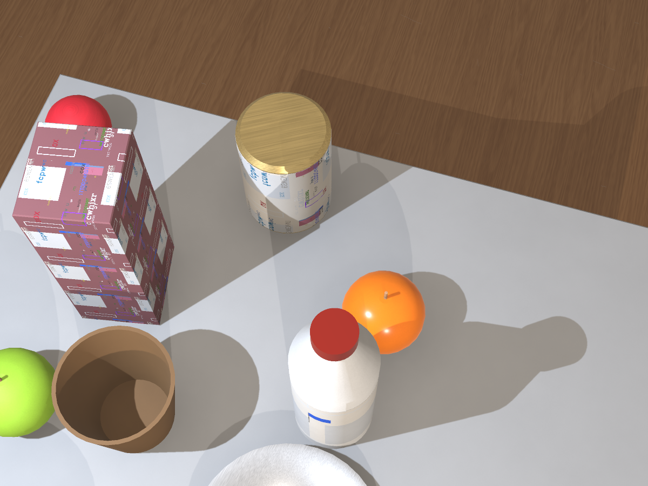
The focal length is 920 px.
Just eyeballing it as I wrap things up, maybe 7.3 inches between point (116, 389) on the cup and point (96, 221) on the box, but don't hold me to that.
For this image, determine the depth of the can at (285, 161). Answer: about 27.1 inches
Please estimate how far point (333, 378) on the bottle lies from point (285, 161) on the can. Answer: about 7.4 inches
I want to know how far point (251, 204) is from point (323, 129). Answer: about 4.1 inches
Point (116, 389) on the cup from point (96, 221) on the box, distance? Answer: about 7.5 inches
